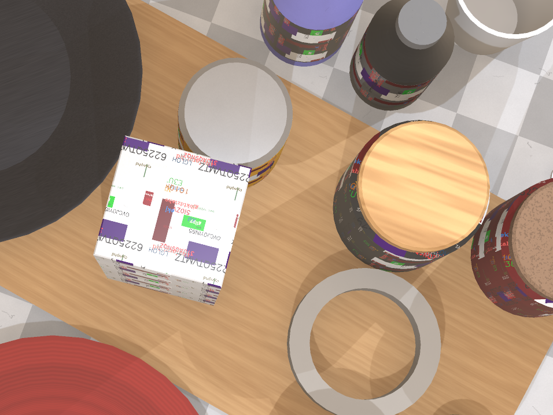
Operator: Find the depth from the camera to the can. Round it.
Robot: 104 centimeters.
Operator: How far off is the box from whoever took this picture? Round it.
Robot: 94 centimeters.
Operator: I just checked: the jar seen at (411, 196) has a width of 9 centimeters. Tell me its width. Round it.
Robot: 9 centimeters.
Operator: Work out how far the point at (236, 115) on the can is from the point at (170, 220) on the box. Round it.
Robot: 13 centimeters.
